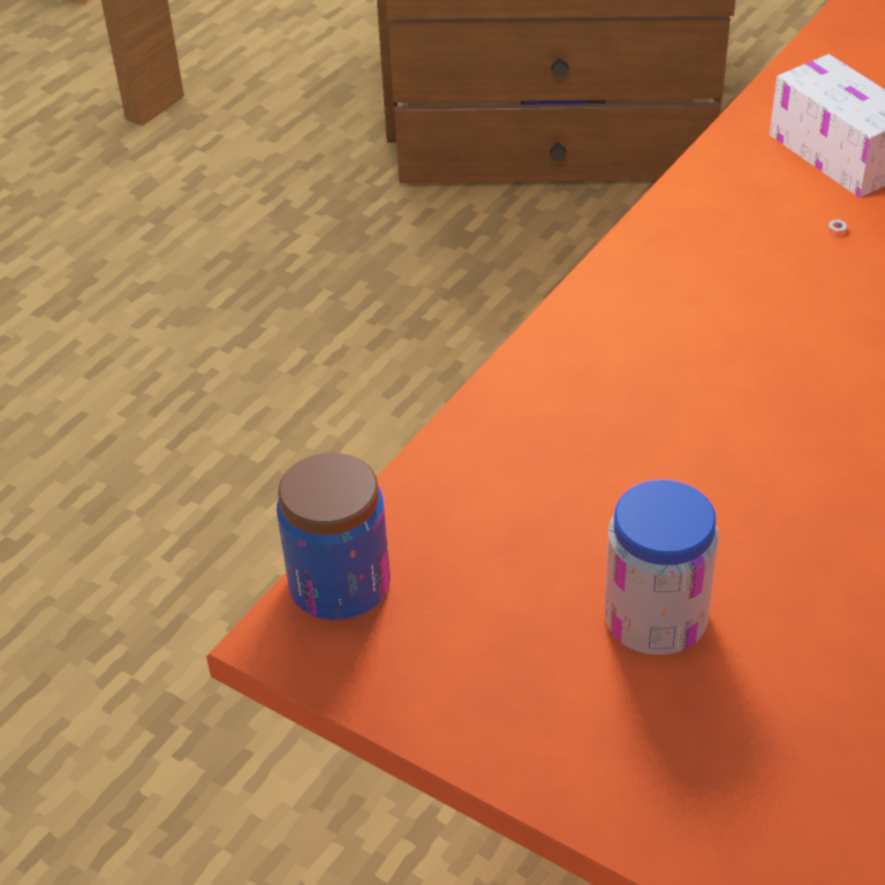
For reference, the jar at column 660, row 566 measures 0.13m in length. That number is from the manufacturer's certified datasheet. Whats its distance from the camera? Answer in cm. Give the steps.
Physical size ≈ 13.0 cm (given)
Endpoints: (655, 654), (667, 479)
Size in the image = √((667 − 655)² + (654 − 479)²) = 175 px
Focal length ≈ 1610 px
Distance from the camera = focal length × physical size / size in the image = 1610 × 13.0 / 175 = 119.6 cm
